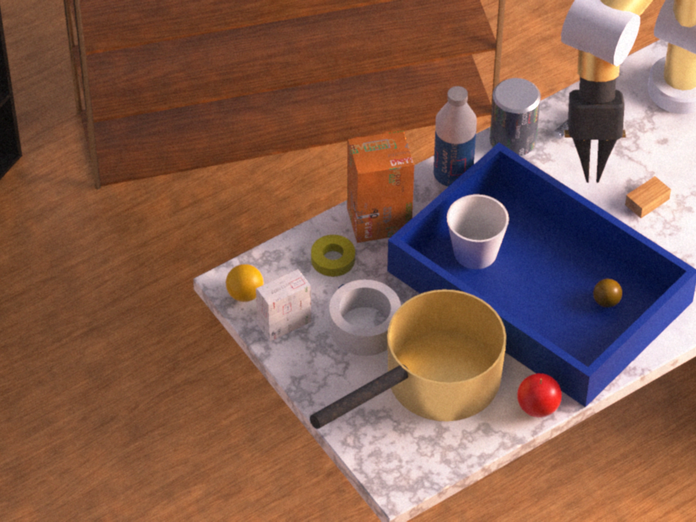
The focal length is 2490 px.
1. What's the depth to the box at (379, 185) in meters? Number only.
3.71
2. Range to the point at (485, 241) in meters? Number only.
3.7
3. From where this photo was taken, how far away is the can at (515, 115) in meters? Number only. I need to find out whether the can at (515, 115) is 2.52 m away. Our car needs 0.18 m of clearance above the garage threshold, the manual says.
3.84
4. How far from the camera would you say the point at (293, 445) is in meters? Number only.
4.63
